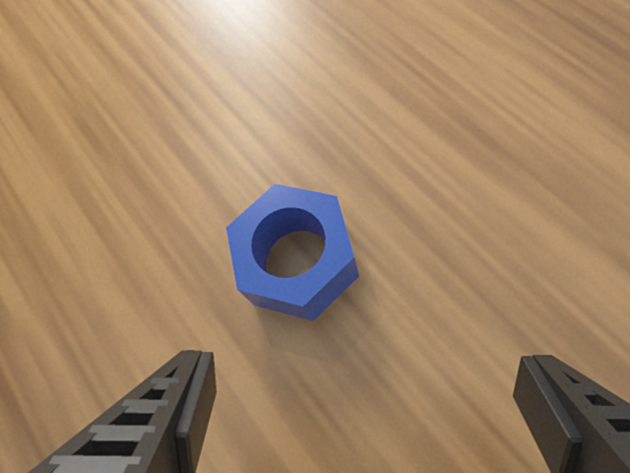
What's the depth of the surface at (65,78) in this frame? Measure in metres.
0.197 m
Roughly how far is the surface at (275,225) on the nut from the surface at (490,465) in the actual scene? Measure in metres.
0.084 m
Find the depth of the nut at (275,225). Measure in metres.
0.149 m
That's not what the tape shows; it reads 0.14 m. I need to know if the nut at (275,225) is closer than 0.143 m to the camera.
yes
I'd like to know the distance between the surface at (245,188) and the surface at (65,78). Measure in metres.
0.086 m
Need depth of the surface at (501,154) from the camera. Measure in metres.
0.147 m
